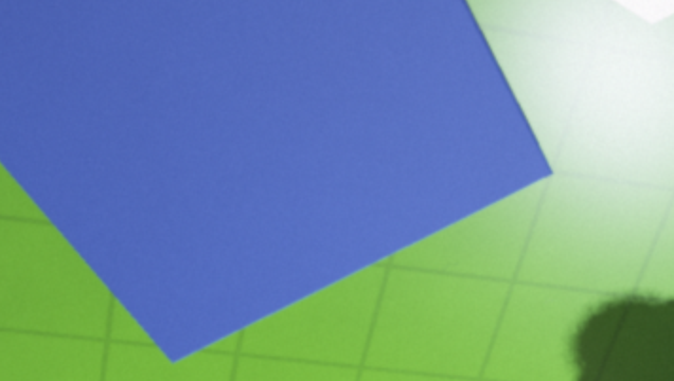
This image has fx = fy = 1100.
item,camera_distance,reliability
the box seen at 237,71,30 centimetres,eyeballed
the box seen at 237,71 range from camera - 29.6 centimetres
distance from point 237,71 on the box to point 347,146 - 3.8 centimetres
